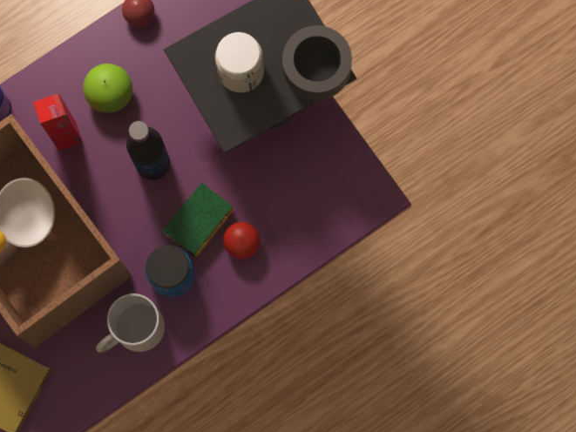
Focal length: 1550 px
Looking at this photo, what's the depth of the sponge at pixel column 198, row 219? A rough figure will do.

260 cm.

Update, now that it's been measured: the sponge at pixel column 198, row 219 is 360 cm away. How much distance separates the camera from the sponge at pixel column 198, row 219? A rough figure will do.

360 cm.

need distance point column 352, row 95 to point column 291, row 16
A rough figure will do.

124 cm.

